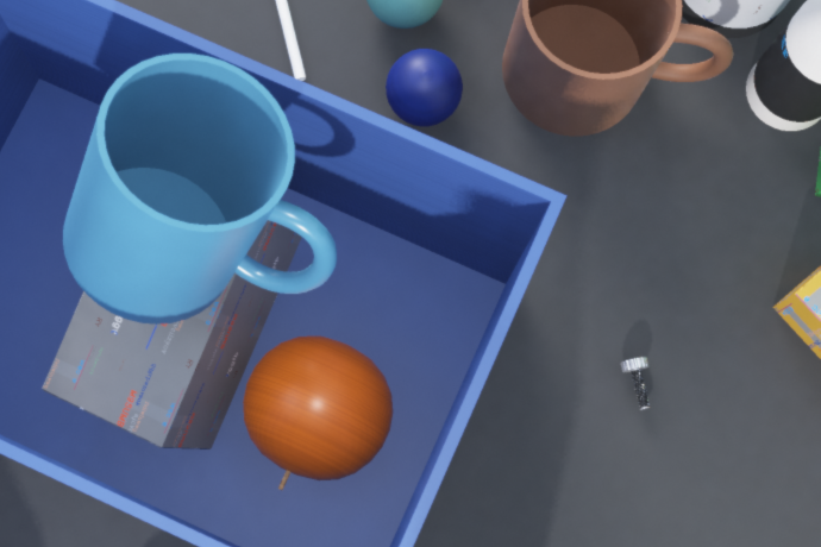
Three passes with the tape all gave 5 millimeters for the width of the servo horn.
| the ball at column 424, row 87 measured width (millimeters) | 42 |
